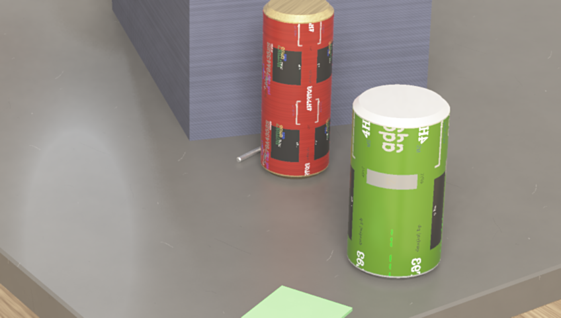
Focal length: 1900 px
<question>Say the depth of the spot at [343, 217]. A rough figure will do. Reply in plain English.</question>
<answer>1.4 m or so.</answer>
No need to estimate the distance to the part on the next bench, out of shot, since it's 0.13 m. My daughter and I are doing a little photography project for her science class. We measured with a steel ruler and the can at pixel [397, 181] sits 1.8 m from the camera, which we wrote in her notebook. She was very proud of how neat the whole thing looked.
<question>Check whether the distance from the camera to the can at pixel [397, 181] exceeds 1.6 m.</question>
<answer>yep</answer>
